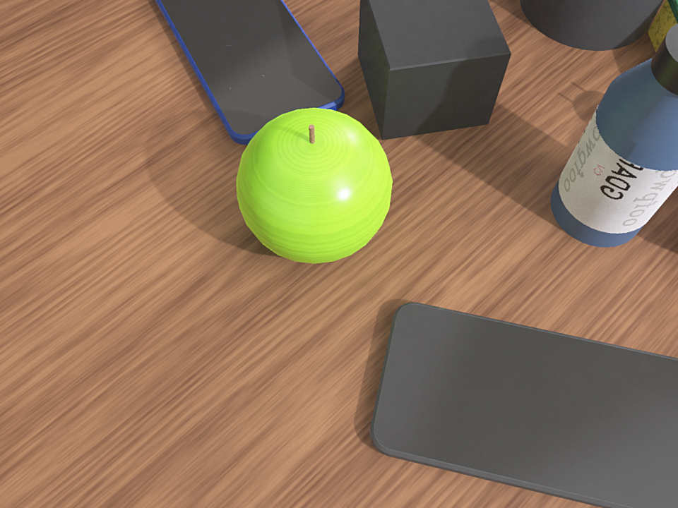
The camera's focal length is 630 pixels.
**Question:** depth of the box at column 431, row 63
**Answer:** about 0.319 m

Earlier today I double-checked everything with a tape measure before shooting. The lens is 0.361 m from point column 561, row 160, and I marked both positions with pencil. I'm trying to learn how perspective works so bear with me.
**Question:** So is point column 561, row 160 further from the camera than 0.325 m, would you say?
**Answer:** yes

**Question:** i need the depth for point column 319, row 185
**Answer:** about 0.273 m

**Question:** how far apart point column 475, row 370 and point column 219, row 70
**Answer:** about 0.232 m

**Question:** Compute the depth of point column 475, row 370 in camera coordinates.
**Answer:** about 0.293 m

